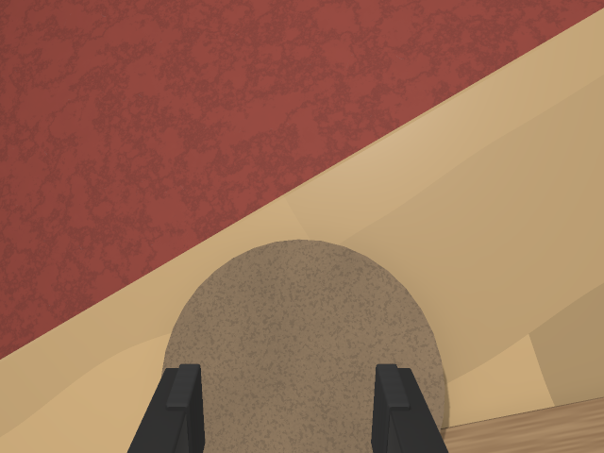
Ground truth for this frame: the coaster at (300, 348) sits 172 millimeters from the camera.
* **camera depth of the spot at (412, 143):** 188 millimeters
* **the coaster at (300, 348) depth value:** 172 millimeters
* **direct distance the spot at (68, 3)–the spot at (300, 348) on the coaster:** 1644 millimeters
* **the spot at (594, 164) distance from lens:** 172 millimeters
